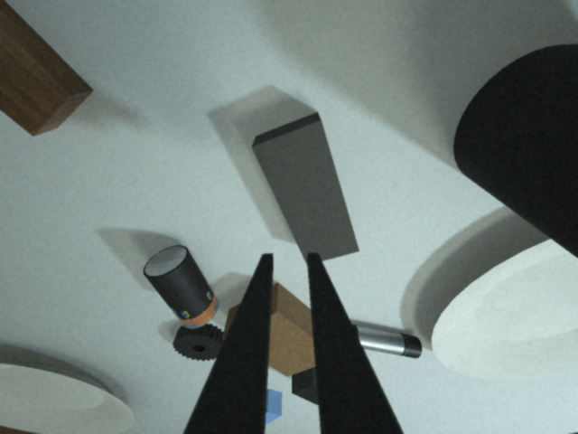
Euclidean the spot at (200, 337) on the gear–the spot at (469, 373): 285 mm
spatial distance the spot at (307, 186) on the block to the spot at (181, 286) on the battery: 114 mm
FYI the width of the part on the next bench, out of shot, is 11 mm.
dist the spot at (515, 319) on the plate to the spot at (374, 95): 260 mm
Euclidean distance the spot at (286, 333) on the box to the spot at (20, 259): 226 mm
